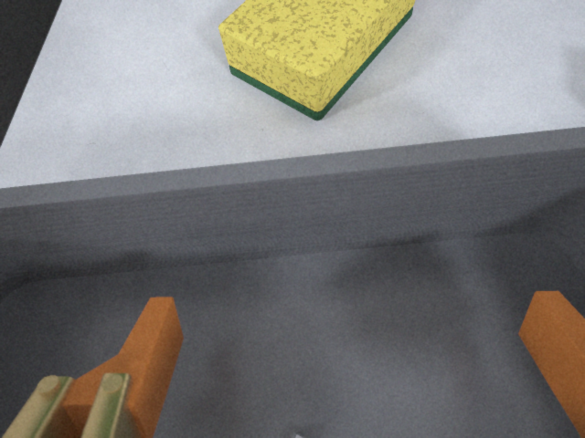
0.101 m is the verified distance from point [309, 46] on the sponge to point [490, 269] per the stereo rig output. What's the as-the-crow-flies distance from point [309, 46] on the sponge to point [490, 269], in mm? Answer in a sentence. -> No need to estimate: it's 101 mm.
